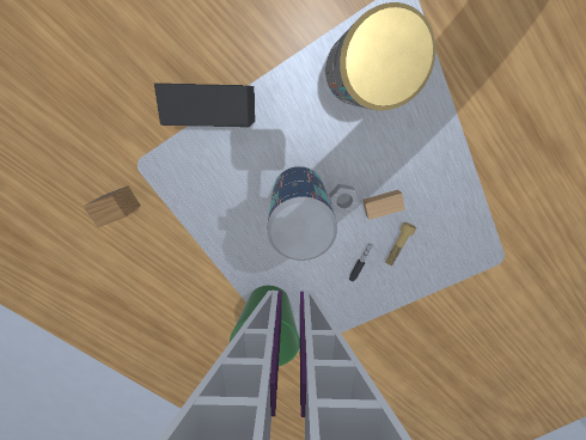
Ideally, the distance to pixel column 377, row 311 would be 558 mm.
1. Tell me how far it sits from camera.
463 mm
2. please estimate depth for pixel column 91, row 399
1456 mm
